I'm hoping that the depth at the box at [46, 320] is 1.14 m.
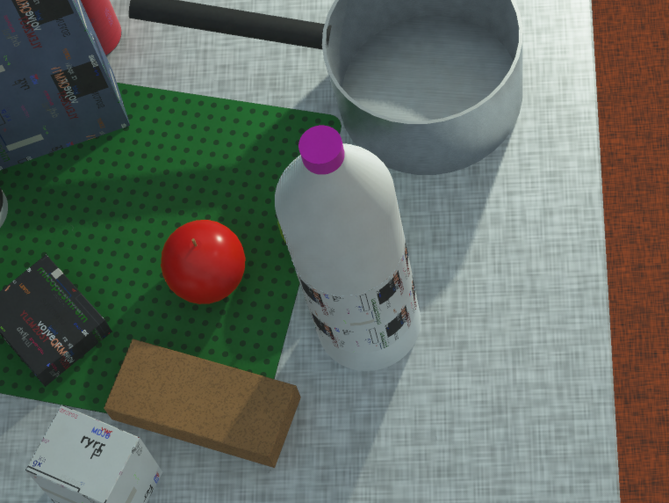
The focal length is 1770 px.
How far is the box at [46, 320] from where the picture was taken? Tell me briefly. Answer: The box at [46, 320] is at a depth of 1.5 m.
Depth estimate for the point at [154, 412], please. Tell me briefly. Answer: Relative to the camera, the point at [154, 412] sits at a depth of 1.45 m.
